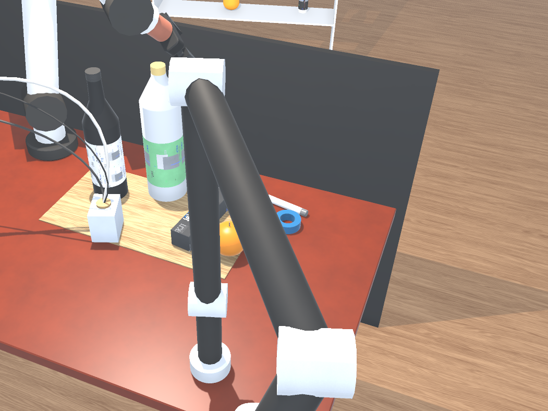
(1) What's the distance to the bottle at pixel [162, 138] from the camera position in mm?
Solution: 1263 millimeters.
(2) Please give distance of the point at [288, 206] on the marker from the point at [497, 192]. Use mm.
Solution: 1579 millimeters.
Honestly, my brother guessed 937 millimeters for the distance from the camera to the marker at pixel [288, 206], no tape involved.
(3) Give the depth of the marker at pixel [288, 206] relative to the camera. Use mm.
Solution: 1360 millimeters.
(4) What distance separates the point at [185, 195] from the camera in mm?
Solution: 1387 millimeters.
